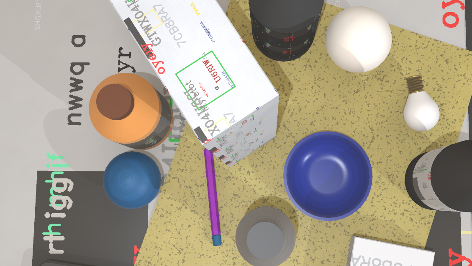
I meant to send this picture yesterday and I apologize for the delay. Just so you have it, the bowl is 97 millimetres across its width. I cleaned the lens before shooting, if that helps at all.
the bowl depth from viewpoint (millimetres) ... 780
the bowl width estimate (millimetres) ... 97
